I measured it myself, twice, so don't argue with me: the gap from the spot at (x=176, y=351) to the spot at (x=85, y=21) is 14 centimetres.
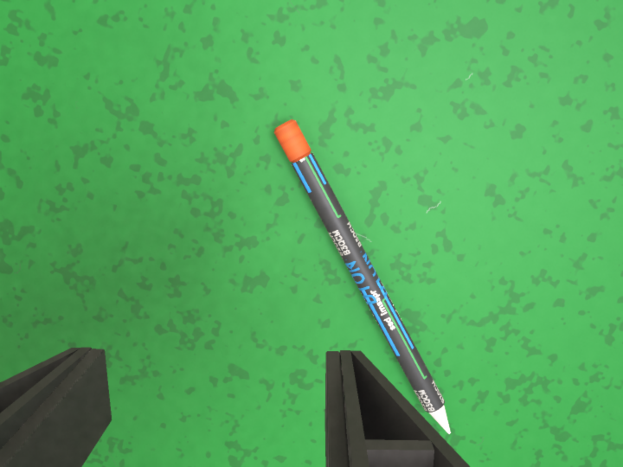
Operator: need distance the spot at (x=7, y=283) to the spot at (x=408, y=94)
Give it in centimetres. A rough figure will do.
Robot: 19
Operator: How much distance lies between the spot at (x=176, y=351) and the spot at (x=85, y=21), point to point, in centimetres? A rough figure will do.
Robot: 14
